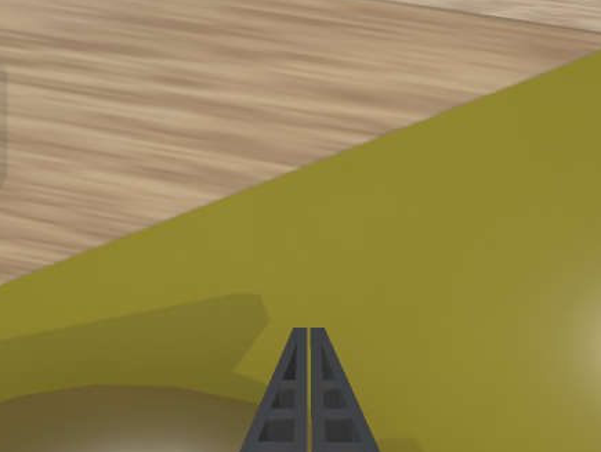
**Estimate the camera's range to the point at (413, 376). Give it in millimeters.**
131

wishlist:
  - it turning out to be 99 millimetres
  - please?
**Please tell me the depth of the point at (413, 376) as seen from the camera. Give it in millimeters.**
131

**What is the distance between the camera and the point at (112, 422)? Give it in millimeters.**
117

